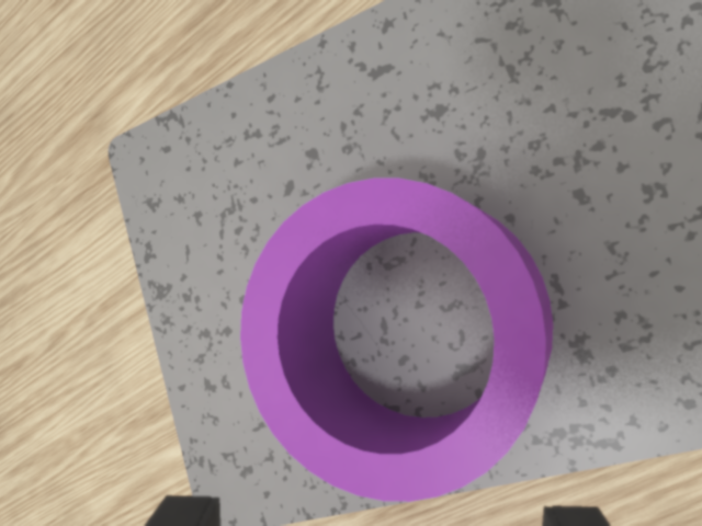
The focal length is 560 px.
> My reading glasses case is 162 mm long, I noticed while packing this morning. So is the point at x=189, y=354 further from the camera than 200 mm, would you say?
yes
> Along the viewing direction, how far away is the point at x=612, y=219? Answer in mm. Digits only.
200
